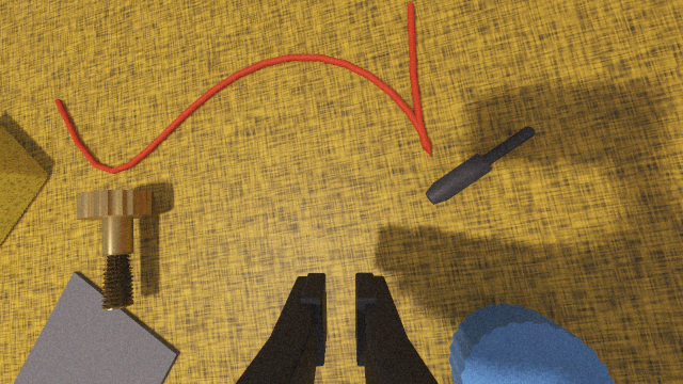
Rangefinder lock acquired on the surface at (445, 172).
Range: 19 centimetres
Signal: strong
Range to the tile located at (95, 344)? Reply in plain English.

The depth is 22.3 centimetres.

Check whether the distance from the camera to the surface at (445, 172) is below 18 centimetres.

No

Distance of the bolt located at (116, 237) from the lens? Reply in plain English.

20 centimetres from the camera.

